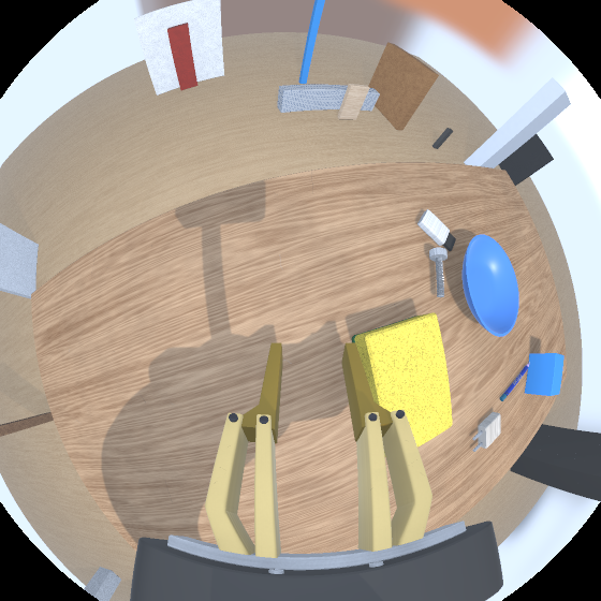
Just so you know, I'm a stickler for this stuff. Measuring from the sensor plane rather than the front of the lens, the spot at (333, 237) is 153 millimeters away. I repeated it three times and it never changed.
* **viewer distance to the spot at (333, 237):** 153 millimeters
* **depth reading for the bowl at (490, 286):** 168 millimeters
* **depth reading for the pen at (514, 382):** 155 millimeters
